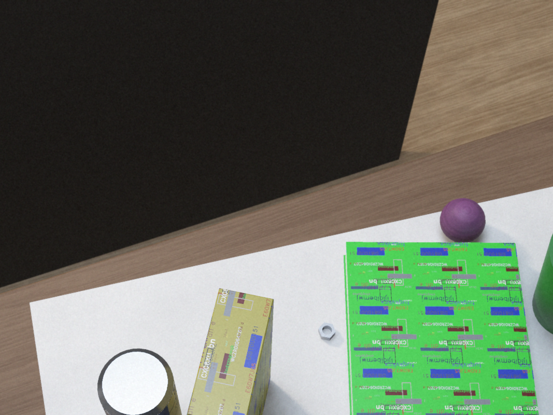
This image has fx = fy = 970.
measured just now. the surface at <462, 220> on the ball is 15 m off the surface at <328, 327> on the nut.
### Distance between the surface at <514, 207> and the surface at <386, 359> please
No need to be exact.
21 centimeters

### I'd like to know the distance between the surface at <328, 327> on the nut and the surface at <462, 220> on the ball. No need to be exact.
About 15 centimeters, going by the photo. Is 15 m a typo?

